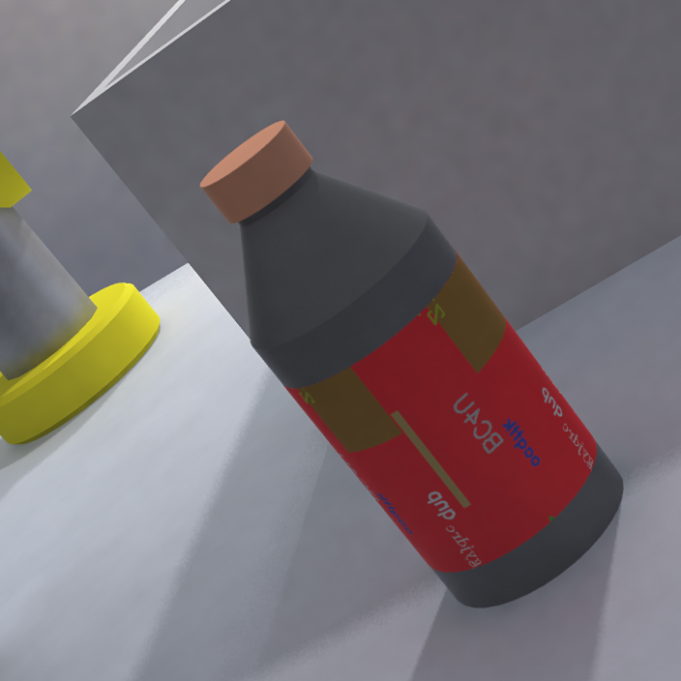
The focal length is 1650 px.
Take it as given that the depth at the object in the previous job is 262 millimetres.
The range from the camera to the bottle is 454 millimetres.
